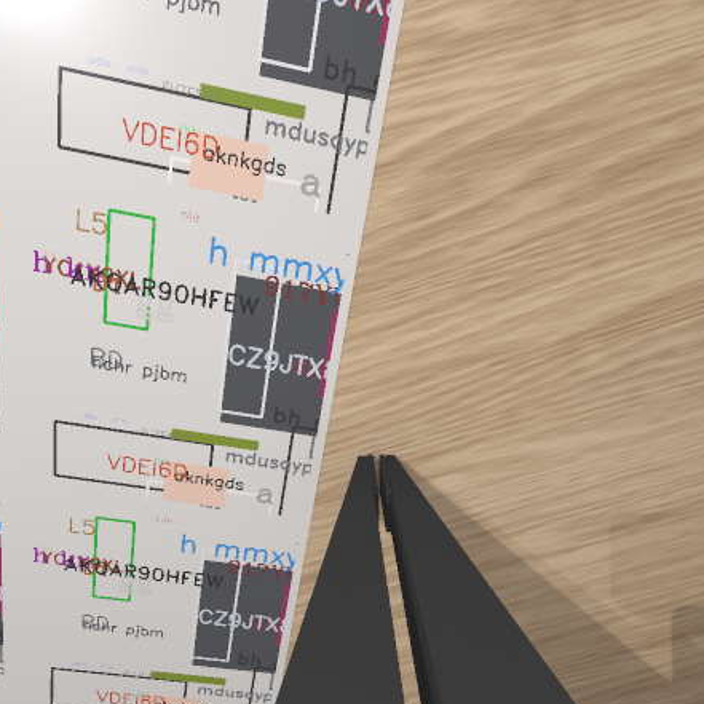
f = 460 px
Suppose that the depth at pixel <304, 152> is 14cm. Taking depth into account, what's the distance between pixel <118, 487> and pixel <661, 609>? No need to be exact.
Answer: ~22cm
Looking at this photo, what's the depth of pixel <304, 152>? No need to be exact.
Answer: 14cm
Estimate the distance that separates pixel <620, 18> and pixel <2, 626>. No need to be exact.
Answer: ~29cm
